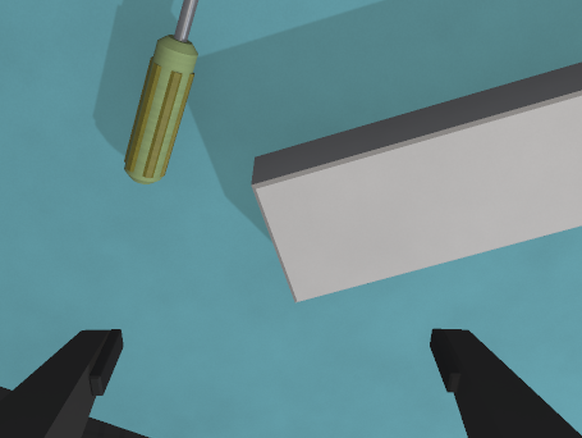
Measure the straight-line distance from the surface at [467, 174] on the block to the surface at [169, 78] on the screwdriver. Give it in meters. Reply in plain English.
About 0.114m apart.
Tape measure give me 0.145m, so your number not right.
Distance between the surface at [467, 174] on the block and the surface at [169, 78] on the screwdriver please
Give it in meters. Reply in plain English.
I'll go with the given 0.145m.
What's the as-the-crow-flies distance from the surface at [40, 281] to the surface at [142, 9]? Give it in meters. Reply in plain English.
Straight line: 0.168m.
